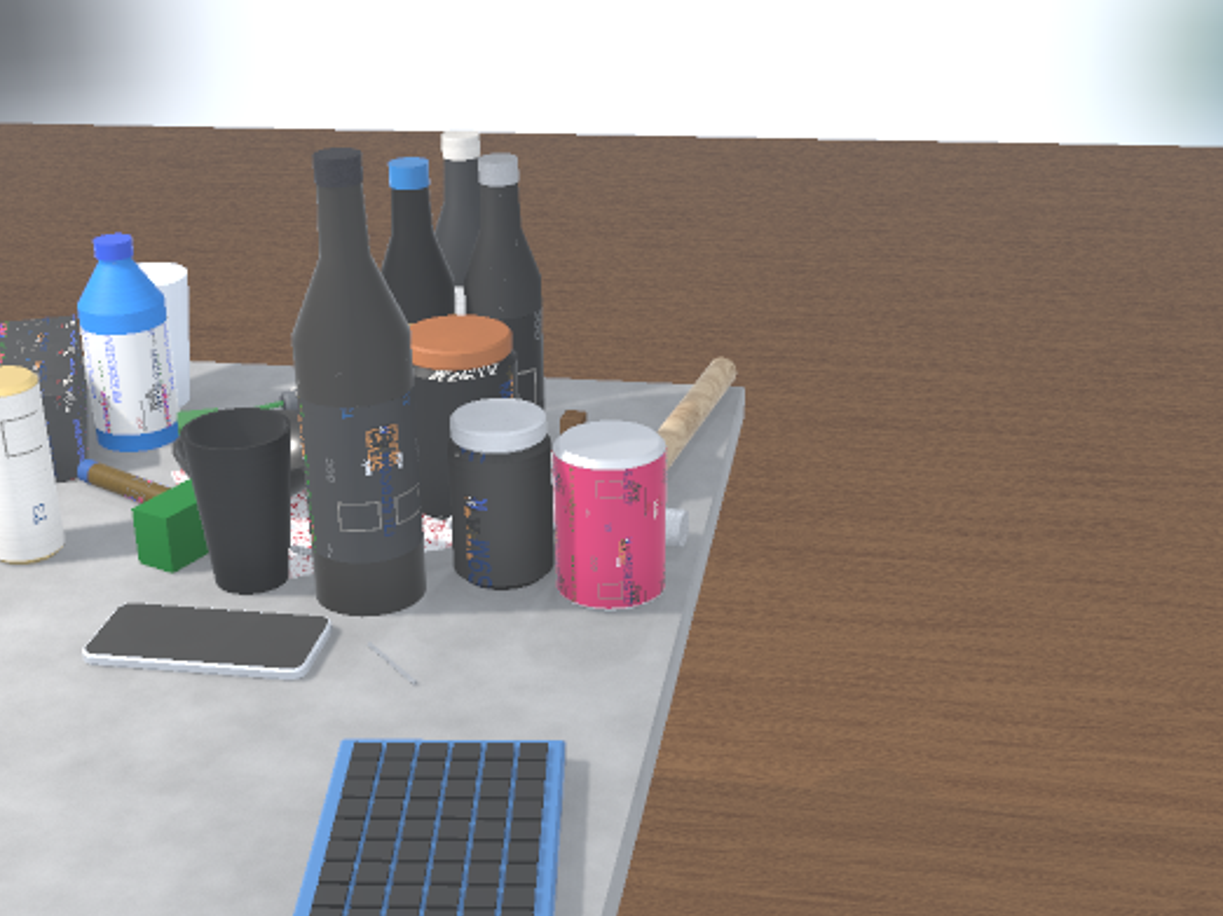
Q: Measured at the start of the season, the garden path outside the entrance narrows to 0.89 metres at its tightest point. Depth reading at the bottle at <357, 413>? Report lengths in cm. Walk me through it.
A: True size ≈ 7.3 cm
Edges: (296, 387), (410, 376)
Apparent size = √((410 − 296)² + (387 − 376)²) = 115 px
Focal length ≈ 1800 px
Depth = focal length × true size / apparent size = 1800 × 7.3 / 115 = 114.3 cm
